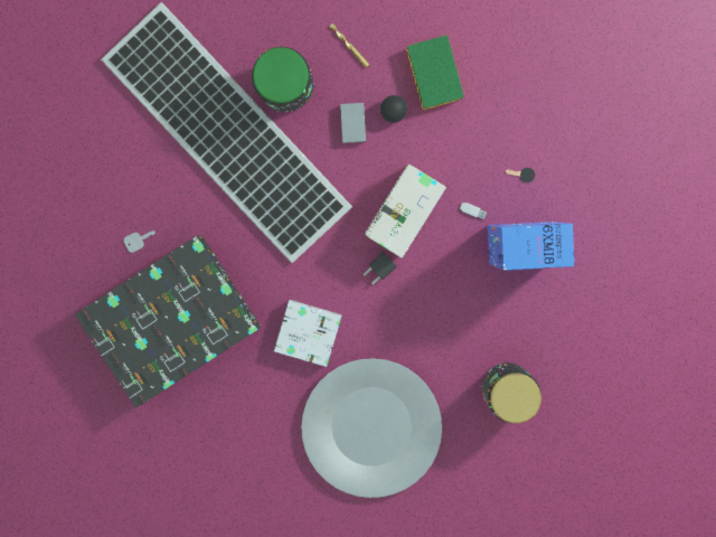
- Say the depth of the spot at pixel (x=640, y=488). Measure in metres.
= 1.83
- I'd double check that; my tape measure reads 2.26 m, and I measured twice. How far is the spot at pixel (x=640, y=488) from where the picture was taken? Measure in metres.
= 2.26
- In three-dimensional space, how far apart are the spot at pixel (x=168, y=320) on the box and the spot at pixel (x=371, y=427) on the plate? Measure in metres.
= 0.45
